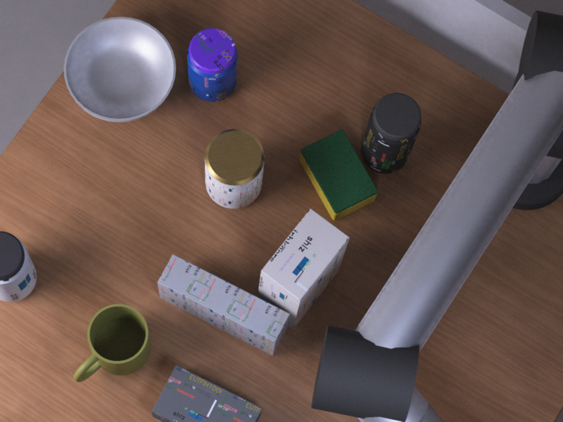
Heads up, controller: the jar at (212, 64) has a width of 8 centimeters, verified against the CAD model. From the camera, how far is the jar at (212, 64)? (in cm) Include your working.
True span ≈ 8.0 cm (from the question)
Opposite edges: (187, 64), (237, 64)
Span in the image = 237 − 187 = 50 px
Focal length ≈ 1470 px
Depth = focal length × true span ÷ span in the image = 1470 × 8.0 ÷ 50 = 235.2 cm
